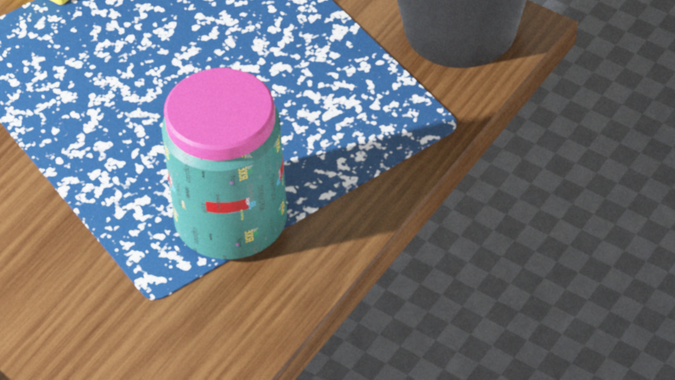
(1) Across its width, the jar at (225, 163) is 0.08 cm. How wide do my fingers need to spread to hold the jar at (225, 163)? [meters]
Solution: That 0.08 cm doesn't fit this picture. I'd estimate 0.08 m.
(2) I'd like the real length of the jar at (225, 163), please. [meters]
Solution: 0.14 m
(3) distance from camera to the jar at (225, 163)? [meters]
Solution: 1.36 m
